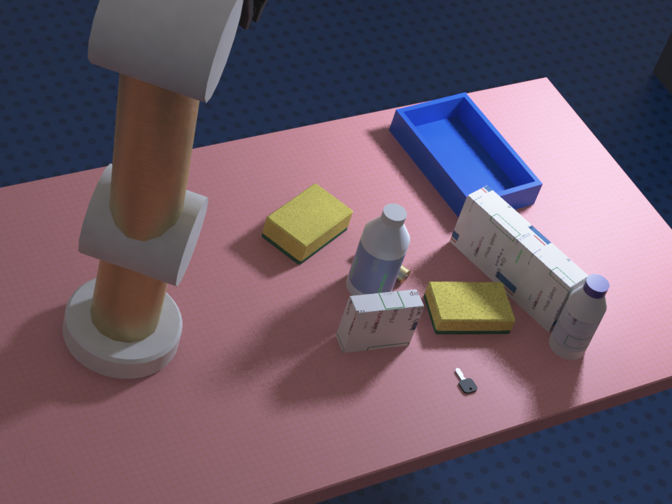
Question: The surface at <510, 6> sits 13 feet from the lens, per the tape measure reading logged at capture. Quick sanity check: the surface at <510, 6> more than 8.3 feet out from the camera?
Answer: Yes

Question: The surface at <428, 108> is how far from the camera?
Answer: 7.8 feet

